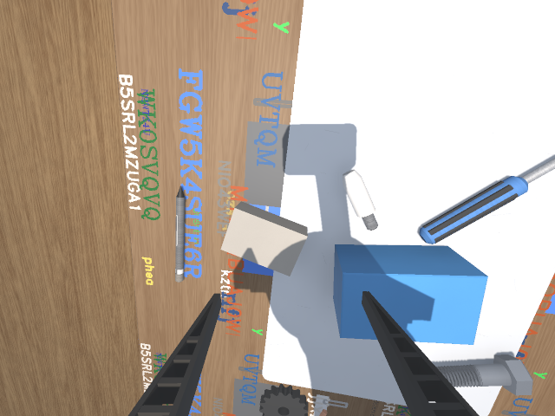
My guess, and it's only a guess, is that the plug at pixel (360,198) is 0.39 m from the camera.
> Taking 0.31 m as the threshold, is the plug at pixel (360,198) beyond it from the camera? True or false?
false
